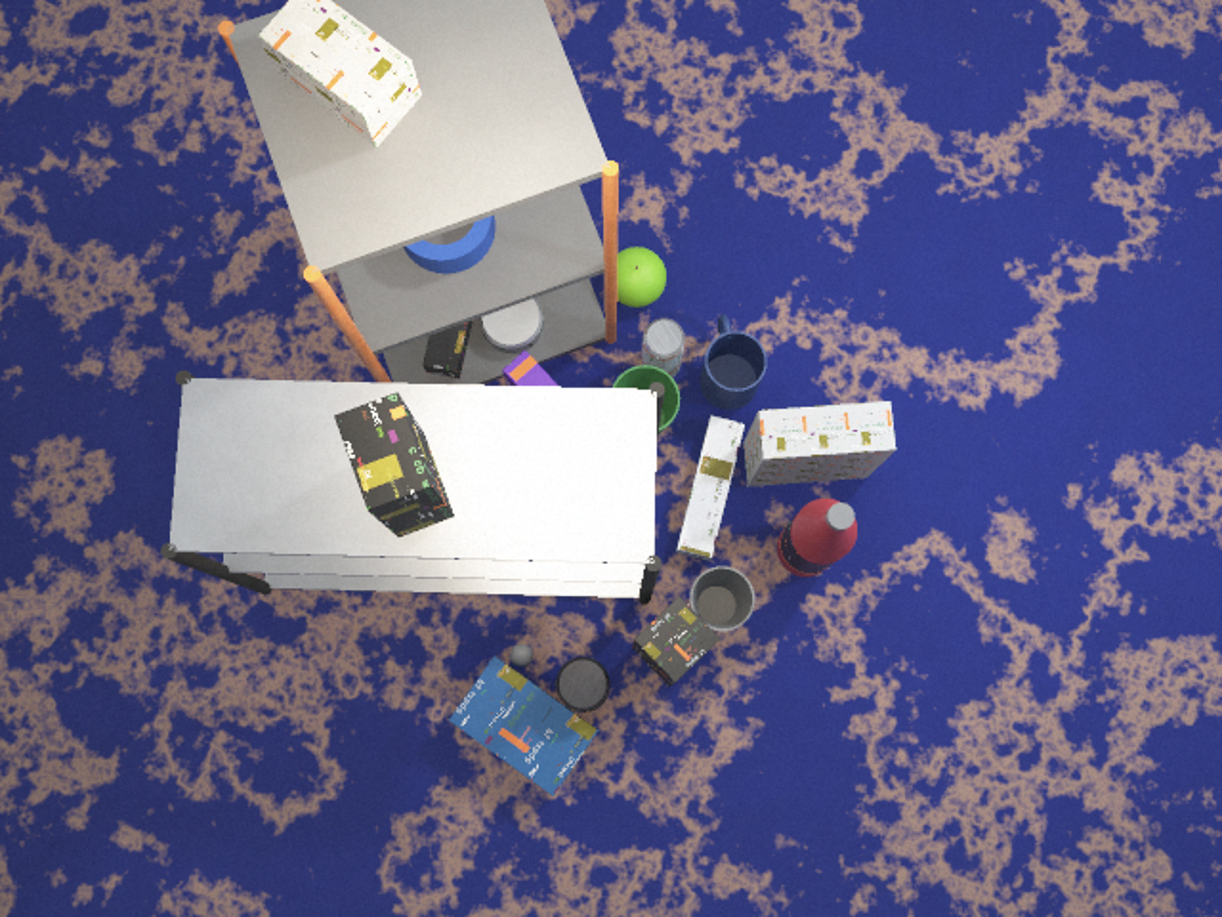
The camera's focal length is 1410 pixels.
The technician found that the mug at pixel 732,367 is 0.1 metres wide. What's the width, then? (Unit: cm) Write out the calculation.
True size = 10.0 cm (given)
So the width is 10.0 cm.
